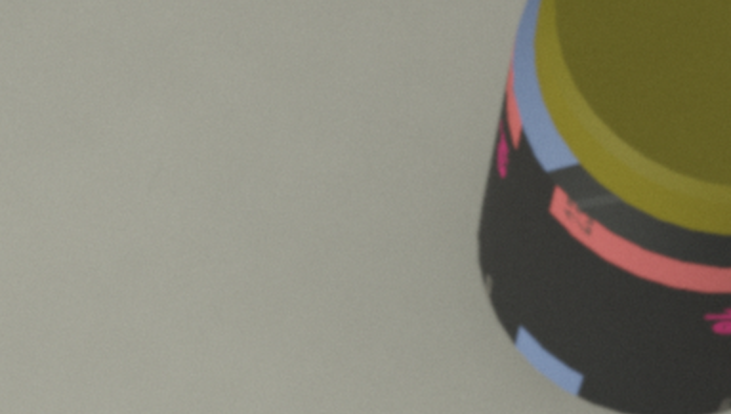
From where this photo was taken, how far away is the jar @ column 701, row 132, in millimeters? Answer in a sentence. The jar @ column 701, row 132 sits about 414 mm away.
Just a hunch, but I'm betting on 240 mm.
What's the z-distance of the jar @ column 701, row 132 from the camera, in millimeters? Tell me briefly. Around 414 mm.
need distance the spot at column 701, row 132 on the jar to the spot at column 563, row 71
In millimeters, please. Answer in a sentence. It's about 24 mm.
